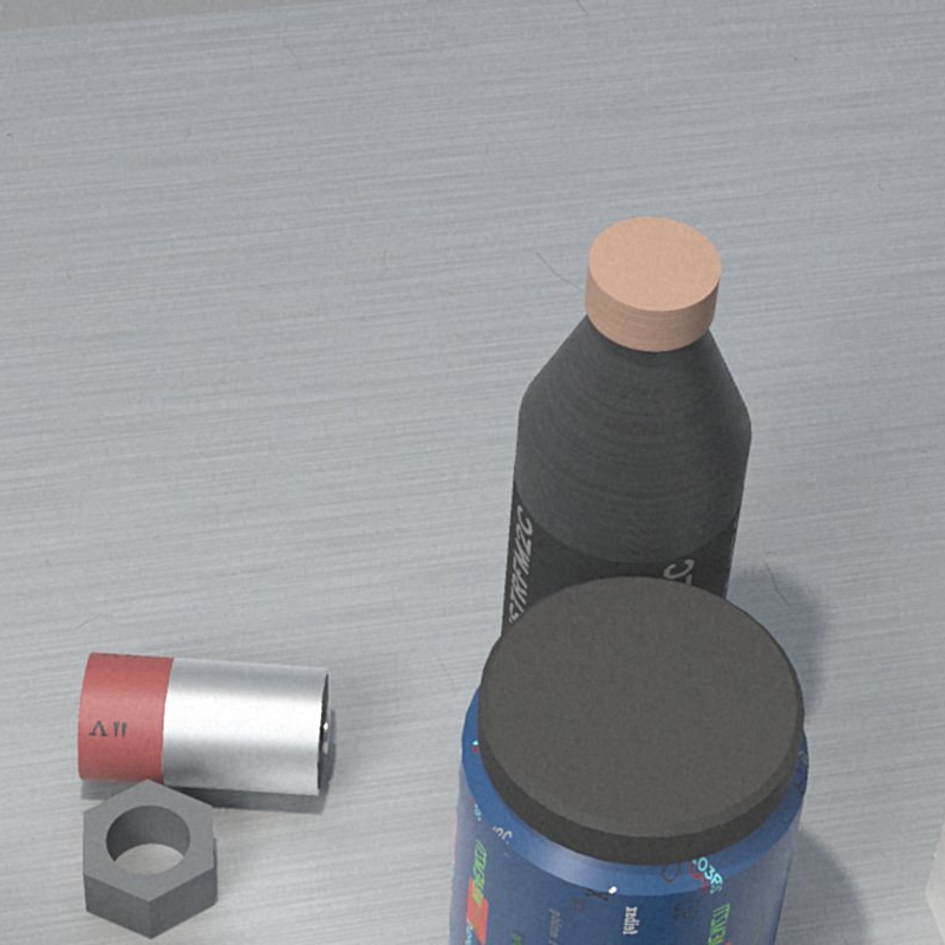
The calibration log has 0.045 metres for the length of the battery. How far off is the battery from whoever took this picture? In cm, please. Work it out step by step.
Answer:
Physical size ≈ 4.5 cm (as stated)
Endpoints: (79, 715), (328, 731)
Apparent size = sqrt((328 - 79)^2 + (731 - 715)^2) = 250 px
Focal length ≈ 3160 px
Distance = focal length * physical size / apparent size = 3160 * 4.5 / 250 = 56.9 cm
